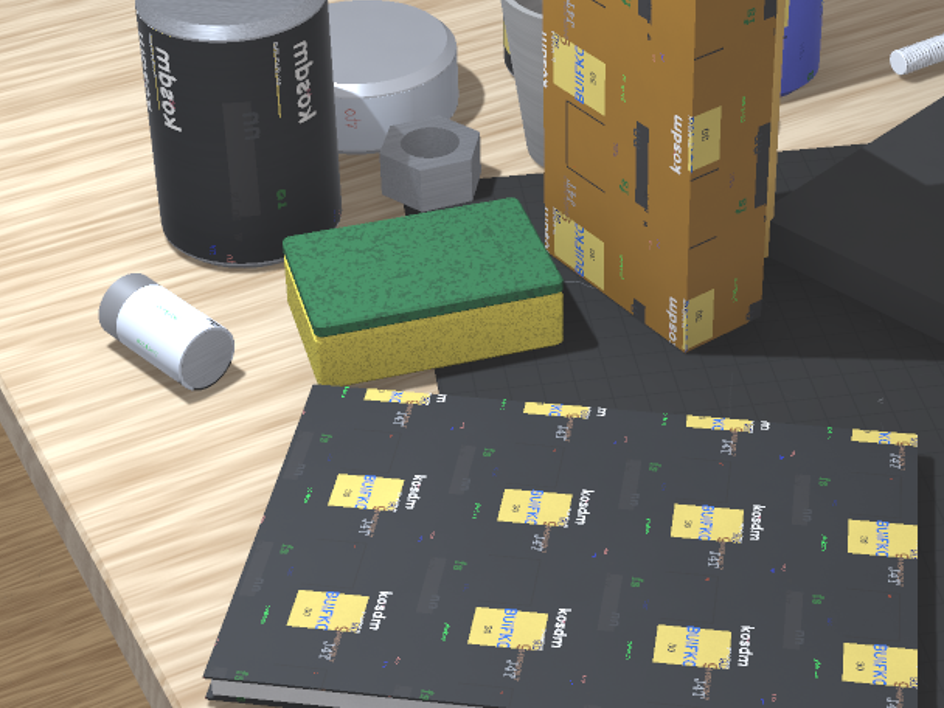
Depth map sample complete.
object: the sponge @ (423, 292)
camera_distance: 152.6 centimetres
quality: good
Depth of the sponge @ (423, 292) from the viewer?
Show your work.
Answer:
Depth = 152.6 cm (your figure)
No estimate is needed, so the answer is 152.6 cm.
